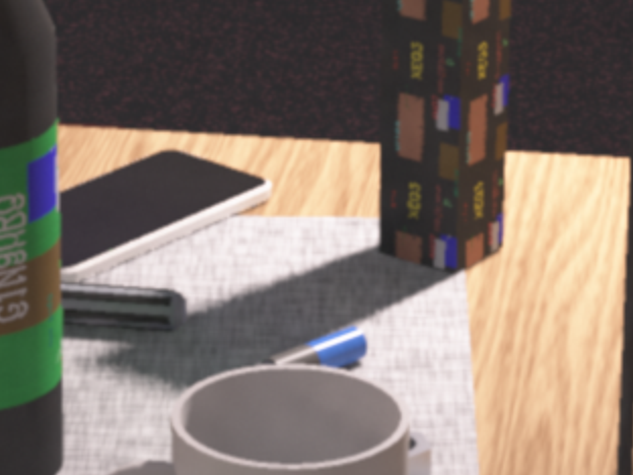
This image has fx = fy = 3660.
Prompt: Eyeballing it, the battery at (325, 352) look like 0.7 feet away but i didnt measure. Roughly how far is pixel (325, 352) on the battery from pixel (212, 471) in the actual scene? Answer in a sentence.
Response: A string stretched from pixel (325, 352) on the battery to pixel (212, 471) would measure 1 foot.

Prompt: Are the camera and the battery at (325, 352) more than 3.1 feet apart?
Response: Yes.

